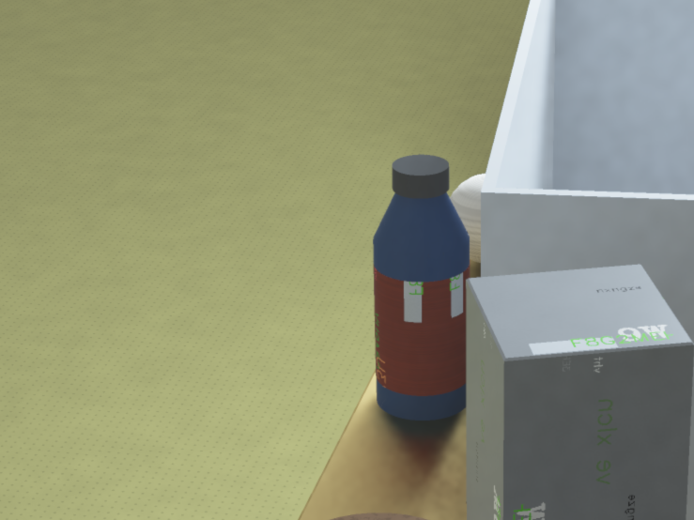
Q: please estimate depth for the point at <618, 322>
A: 703 mm
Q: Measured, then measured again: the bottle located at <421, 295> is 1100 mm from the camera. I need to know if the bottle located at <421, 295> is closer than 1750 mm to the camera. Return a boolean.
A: True
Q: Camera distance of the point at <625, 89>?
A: 1236 mm
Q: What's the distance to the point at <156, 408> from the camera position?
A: 2873 mm
